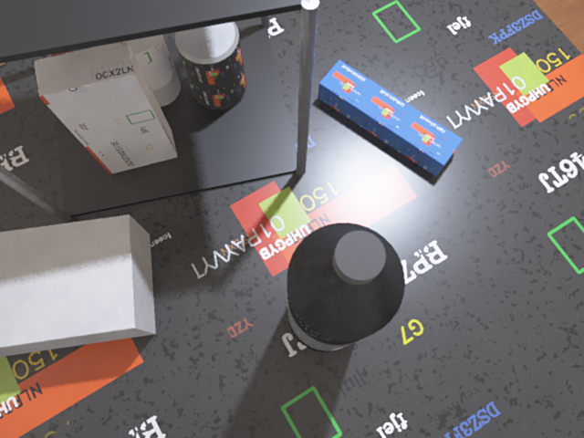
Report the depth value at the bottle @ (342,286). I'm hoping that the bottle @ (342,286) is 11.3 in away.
12.3 in

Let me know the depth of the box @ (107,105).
19.5 in

